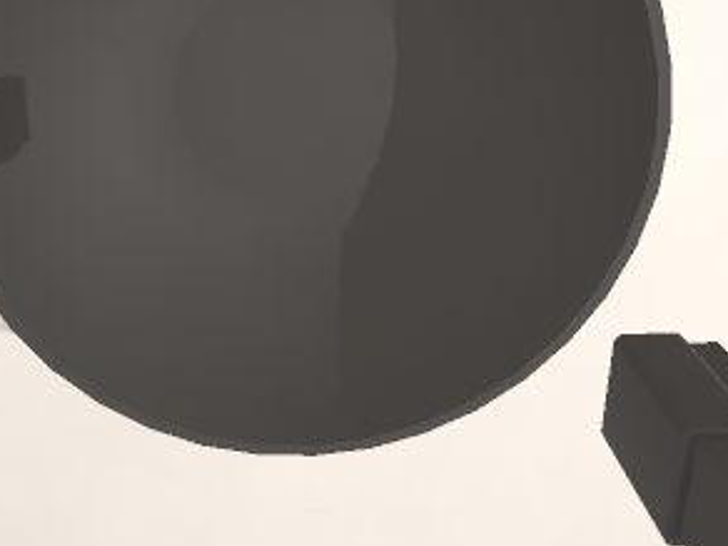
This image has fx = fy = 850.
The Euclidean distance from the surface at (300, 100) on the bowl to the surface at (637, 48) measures 3.3 in.
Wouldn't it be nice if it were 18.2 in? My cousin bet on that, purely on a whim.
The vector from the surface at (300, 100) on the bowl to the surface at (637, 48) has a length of 3.3 in.
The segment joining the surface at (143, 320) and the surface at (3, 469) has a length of 3.6 in.
